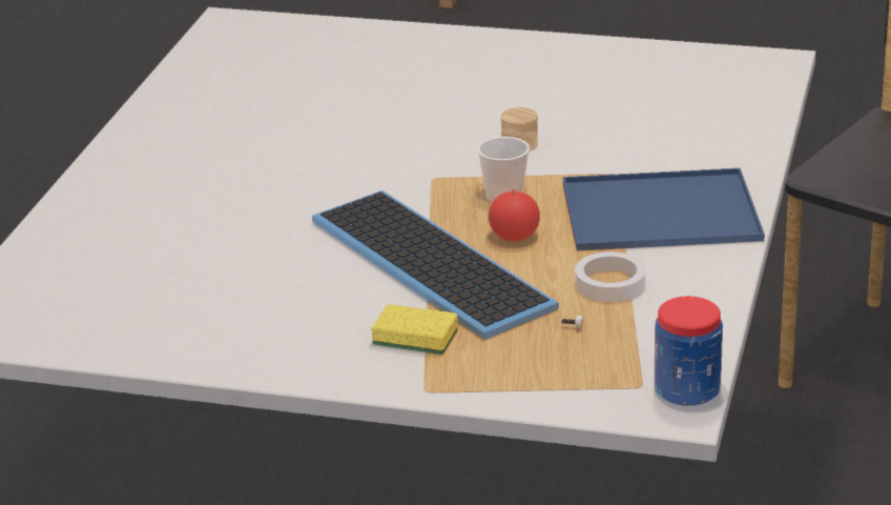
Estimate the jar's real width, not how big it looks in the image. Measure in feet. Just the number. 0.3
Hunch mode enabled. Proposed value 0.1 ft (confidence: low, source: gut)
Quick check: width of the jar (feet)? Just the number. 0.3
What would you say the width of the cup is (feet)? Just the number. 0.2
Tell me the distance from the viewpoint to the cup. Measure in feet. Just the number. 10.6
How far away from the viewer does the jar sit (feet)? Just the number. 9
